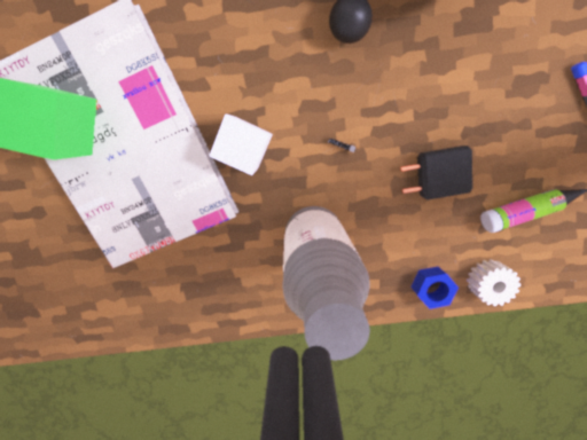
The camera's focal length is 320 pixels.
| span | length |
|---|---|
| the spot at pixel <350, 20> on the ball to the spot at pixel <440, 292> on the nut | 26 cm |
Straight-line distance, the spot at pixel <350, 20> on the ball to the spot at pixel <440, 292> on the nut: 26 cm.
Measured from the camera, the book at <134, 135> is 26.8 cm away.
